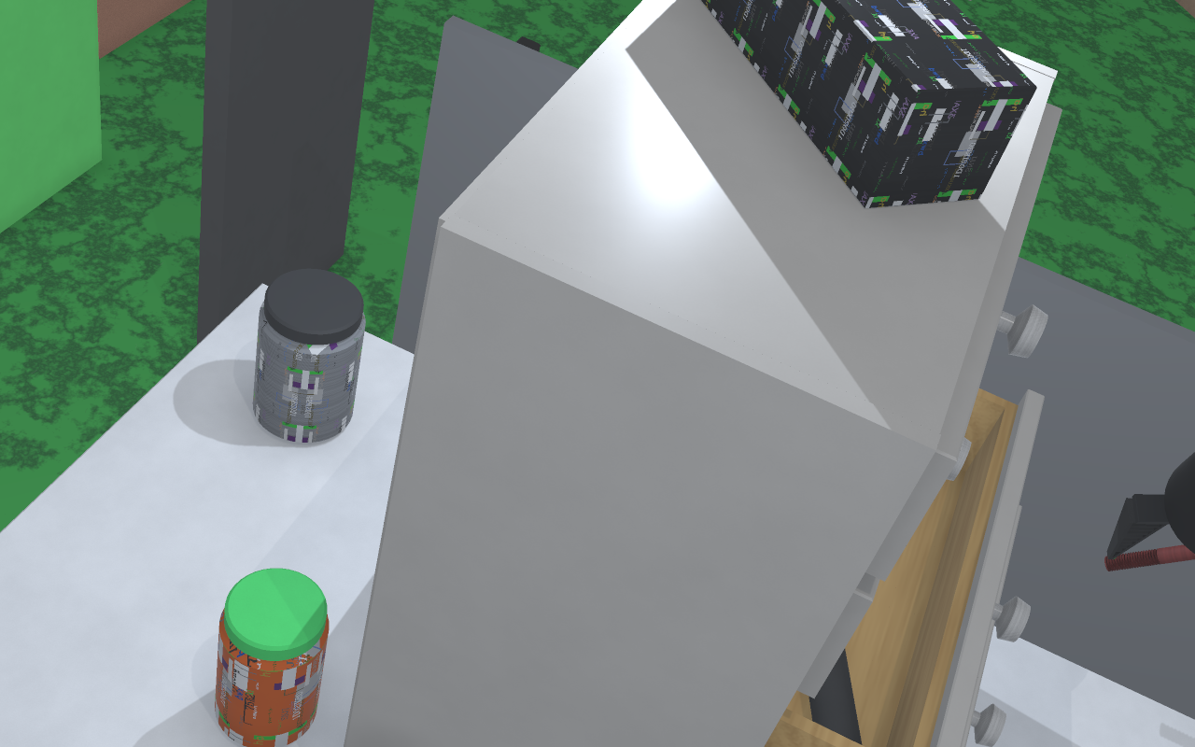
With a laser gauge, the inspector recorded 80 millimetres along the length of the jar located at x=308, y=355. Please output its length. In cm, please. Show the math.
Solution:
Physical span = 8.0 cm (given)
Answer: 8.0 cm
